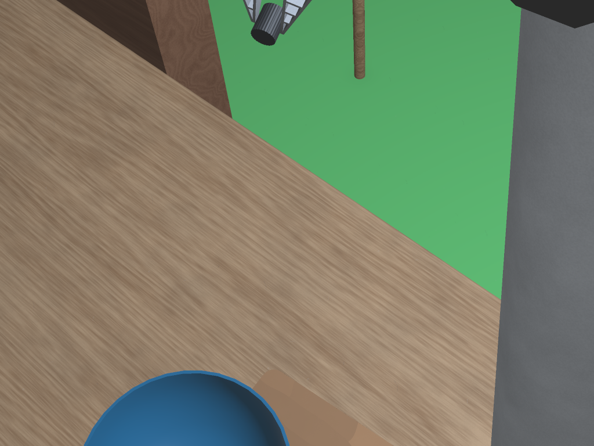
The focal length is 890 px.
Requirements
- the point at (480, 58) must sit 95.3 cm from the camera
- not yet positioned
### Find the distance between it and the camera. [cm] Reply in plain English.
Somewhere near 226.3 cm.

